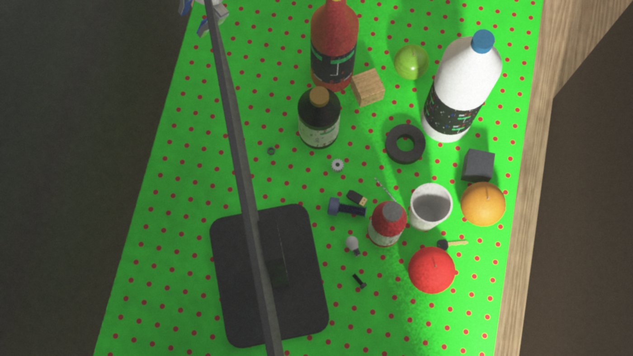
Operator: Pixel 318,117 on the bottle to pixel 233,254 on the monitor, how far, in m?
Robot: 0.271 m.
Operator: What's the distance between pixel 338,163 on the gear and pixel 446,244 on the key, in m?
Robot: 0.228 m.
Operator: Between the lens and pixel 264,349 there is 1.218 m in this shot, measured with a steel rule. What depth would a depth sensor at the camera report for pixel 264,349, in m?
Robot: 1.218 m.
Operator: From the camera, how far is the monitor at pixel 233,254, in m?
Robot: 1.251 m.
